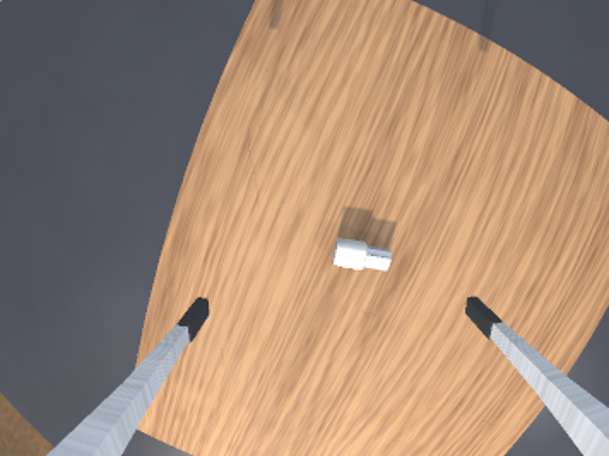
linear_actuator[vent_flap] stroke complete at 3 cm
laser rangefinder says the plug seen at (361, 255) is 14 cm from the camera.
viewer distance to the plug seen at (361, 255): 14 cm.
